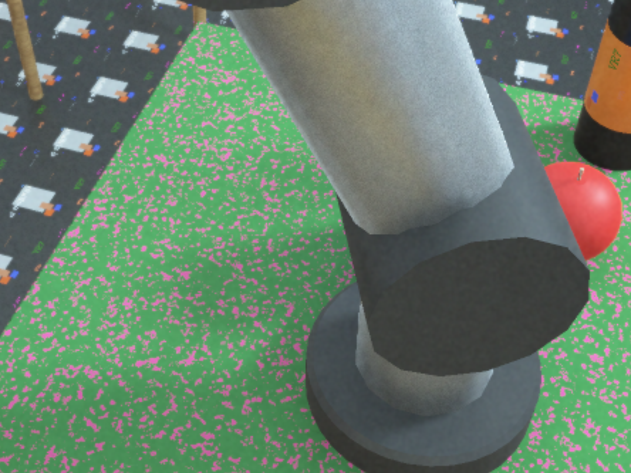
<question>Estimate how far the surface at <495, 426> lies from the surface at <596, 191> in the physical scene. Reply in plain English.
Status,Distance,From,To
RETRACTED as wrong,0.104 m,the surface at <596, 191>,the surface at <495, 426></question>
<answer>roughly 0.185 m</answer>
